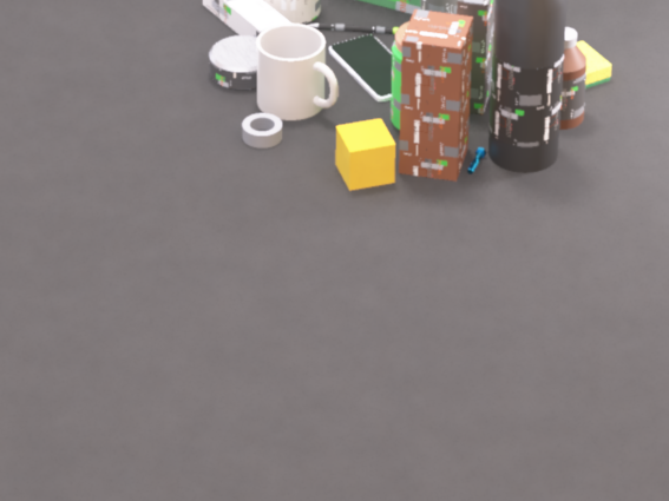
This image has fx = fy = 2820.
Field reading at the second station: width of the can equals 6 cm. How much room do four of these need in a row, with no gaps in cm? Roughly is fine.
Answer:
24 cm
